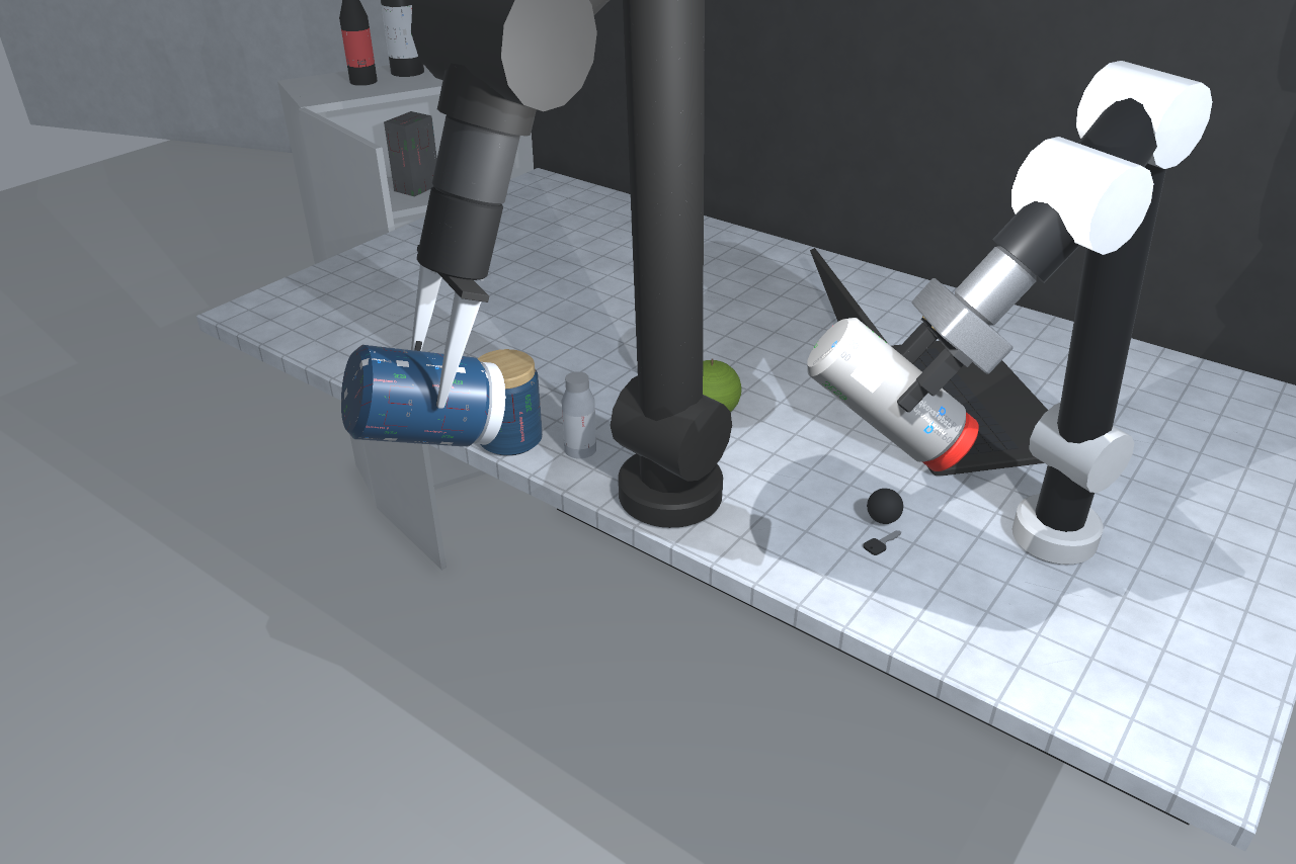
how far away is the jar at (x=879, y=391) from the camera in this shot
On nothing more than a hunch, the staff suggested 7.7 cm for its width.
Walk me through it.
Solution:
Physical size ≈ 6.2 cm
Opposite edges: (870, 424), (916, 367)
Size in pixels = √((916 − 870)² + (424 − 367)²) = 73 px
Focal length ≈ 1030 px
Depth = focal length × physical size ÷ size in pixels = 1030 × 6.2 ÷ 73 = 87.5 cm
